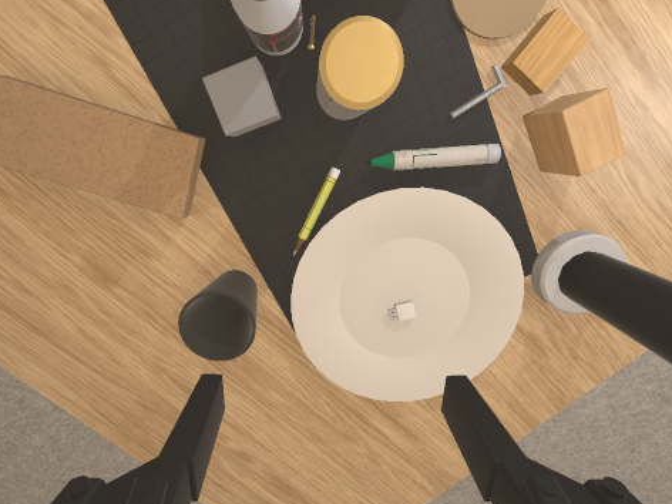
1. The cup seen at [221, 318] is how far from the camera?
39.4 cm
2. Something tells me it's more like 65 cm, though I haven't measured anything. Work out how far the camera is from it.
39.4 cm
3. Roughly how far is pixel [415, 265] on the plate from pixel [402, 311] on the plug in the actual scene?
5.2 cm
